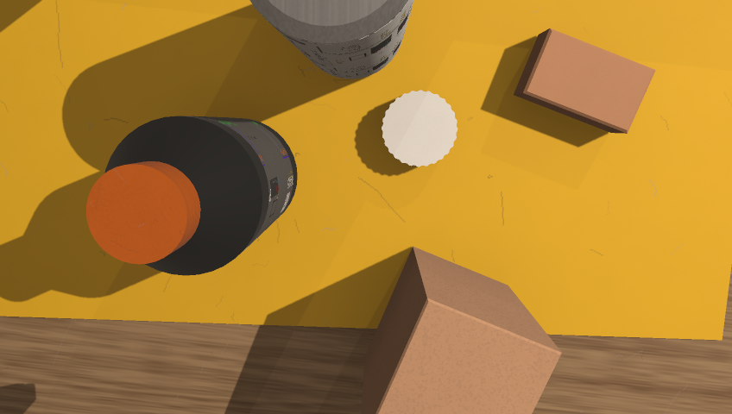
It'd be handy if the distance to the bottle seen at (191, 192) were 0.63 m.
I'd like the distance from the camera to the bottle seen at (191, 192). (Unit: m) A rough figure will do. 0.17 m
